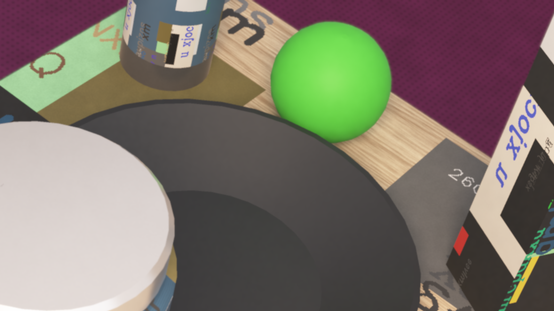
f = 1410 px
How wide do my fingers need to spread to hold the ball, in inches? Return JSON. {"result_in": 2.2}
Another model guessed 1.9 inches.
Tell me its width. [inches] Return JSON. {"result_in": 2.2}
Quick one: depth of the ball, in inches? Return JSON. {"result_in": 24.9}
